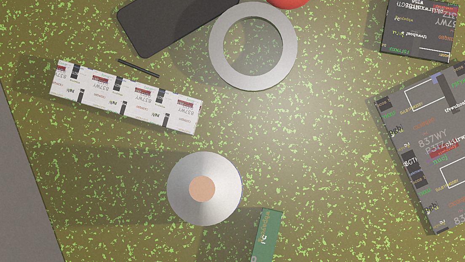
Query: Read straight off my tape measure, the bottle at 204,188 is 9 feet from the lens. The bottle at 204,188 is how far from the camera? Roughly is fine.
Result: The camera is 9 feet from the bottle at 204,188.
